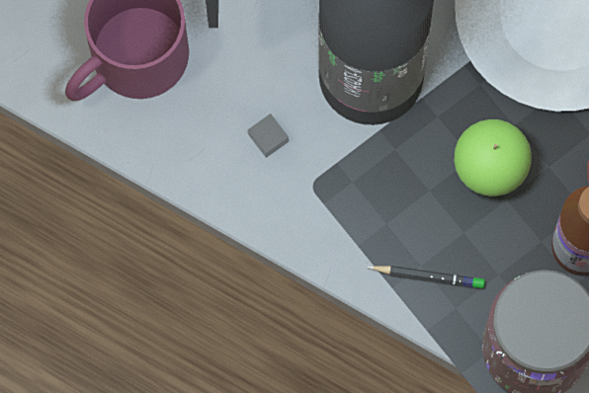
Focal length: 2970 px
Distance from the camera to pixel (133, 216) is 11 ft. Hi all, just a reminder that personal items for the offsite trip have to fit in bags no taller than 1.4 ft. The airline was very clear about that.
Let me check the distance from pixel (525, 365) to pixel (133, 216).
I get 4 ft.
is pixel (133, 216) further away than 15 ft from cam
No
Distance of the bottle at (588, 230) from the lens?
The depth is 8 ft.
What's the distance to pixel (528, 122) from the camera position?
The depth is 8 ft.
